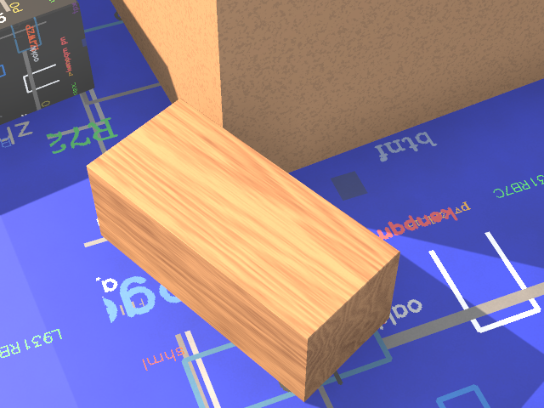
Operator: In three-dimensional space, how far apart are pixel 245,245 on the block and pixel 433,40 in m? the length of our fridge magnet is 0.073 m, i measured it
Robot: approx. 0.146 m
